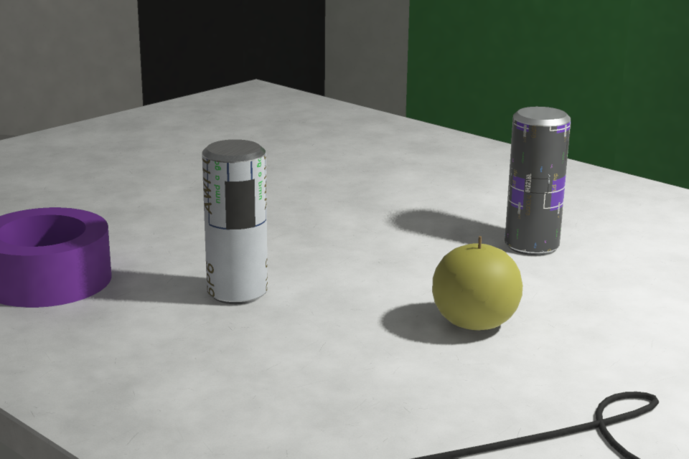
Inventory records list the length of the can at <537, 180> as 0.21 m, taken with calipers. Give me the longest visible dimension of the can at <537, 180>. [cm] 21 cm.
